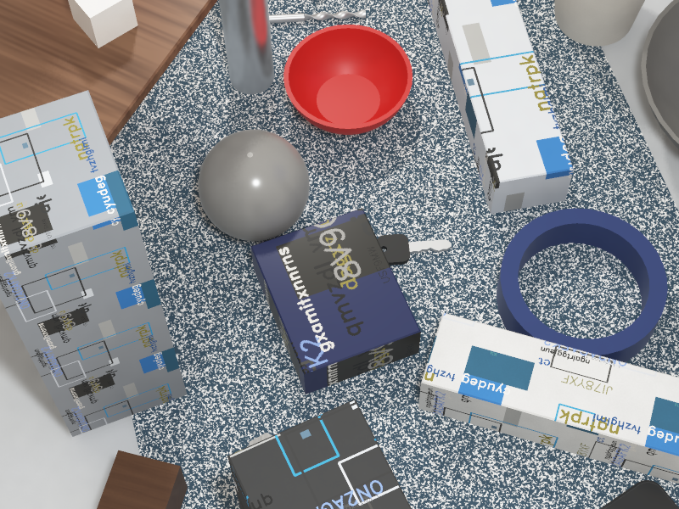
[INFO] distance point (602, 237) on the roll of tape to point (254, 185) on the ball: 212 mm.
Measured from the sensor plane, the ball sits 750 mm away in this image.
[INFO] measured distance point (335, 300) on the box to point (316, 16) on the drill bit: 228 mm.
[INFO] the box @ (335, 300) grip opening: 73 mm.
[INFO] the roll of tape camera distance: 787 mm.
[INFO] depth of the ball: 750 mm.
